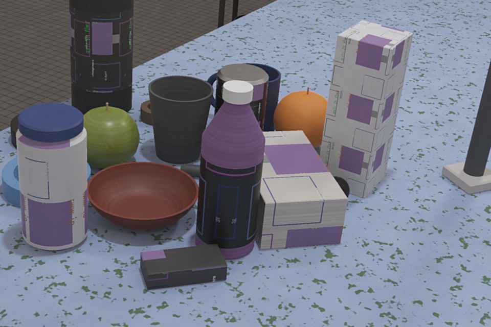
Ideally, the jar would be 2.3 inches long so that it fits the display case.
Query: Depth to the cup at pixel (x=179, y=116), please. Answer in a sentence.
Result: The cup at pixel (x=179, y=116) has a depth from the camera of 38.4 inches.
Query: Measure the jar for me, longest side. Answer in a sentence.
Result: The true length of the jar, not its pixel size, is 6.1 inches.
